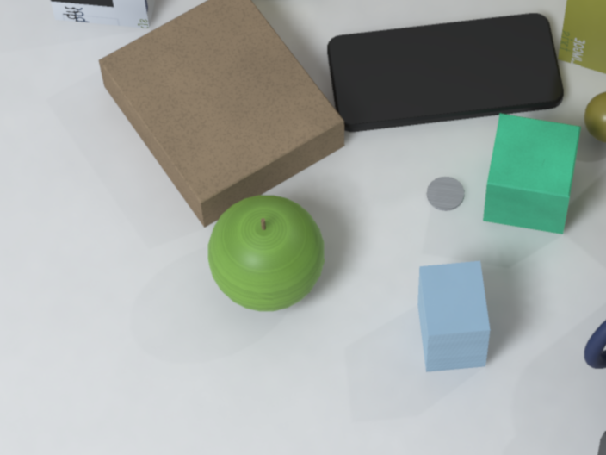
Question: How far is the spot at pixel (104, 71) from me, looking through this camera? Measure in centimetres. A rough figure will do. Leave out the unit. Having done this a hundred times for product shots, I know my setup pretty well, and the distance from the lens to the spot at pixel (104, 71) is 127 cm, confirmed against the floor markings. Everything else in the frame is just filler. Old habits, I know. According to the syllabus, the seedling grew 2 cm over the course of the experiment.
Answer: 127

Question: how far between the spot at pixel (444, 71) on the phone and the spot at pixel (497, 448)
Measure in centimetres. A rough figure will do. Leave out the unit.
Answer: 25

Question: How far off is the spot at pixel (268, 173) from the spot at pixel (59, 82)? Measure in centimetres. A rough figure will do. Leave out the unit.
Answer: 16

